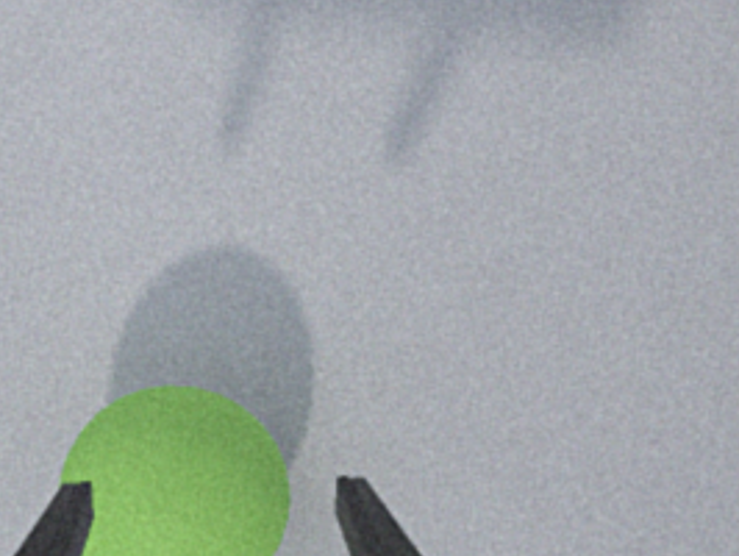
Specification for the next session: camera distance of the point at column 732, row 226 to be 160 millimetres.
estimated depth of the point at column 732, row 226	212 millimetres.
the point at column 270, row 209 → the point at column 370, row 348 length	42 millimetres.
